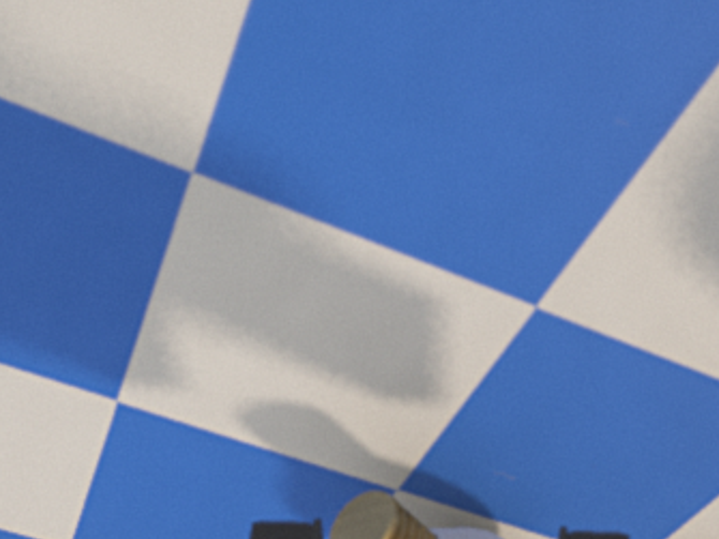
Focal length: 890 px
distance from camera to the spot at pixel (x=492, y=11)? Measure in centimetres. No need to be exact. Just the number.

10

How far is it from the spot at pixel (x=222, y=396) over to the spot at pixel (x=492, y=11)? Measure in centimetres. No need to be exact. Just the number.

8

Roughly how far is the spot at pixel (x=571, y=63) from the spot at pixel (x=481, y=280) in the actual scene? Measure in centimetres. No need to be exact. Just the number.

3

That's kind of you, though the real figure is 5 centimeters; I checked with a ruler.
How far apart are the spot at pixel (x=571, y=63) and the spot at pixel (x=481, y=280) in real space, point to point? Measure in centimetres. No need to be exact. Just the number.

5

